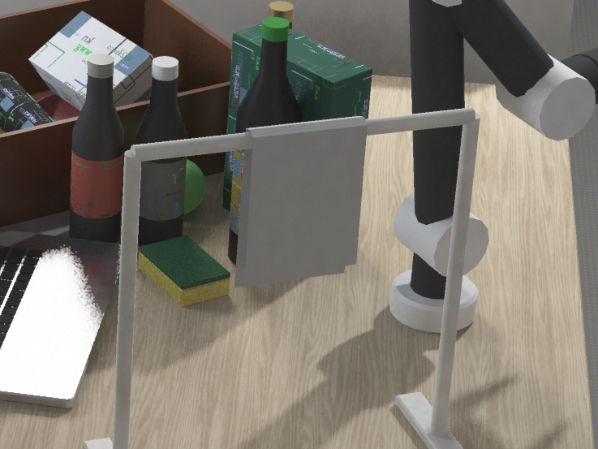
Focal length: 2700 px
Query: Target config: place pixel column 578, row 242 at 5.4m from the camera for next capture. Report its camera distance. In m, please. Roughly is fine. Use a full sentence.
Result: Seen from the camera, pixel column 578, row 242 lies at a depth of 4.7m.
